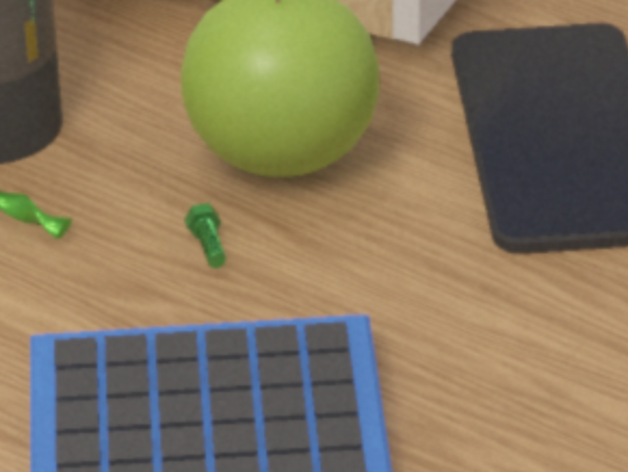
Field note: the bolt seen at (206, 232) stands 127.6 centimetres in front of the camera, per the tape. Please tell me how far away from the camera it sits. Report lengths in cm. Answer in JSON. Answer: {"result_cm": 127.6}
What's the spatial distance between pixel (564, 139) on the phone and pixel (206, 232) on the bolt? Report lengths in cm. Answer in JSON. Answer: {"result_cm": 16.1}
